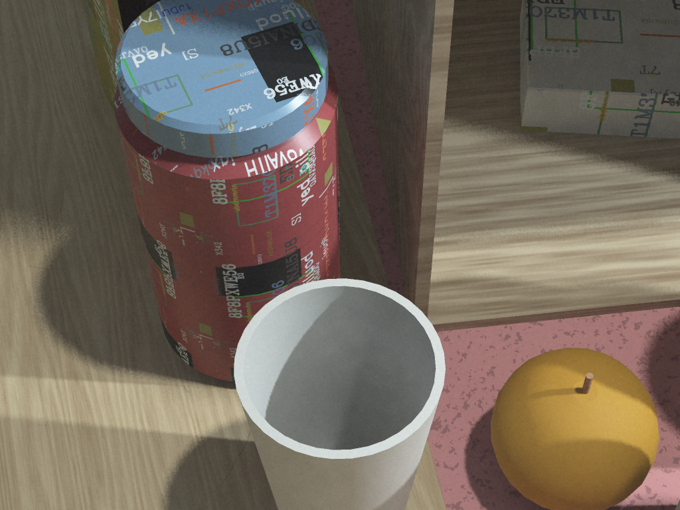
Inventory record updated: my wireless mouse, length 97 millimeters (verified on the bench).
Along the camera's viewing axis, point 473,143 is 567 millimeters out.
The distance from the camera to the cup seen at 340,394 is 448 millimeters.
